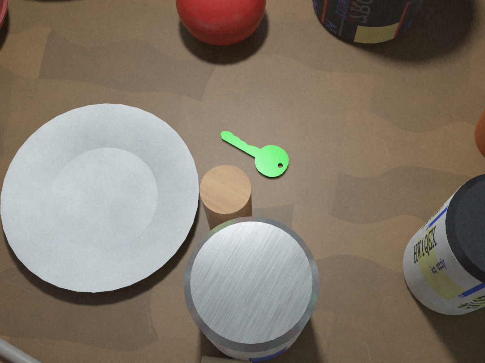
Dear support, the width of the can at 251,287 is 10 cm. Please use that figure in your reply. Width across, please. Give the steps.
Real size = 10.0 cm, as given
There's nothing to calculate: the width is 10.0 cm.
